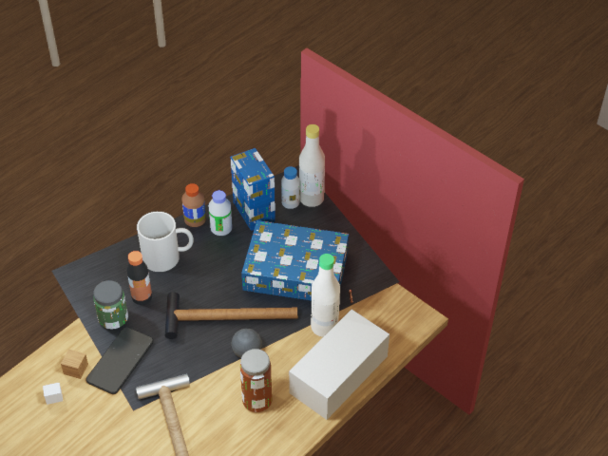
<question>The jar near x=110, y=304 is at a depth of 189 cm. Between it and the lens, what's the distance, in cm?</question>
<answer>189 cm</answer>
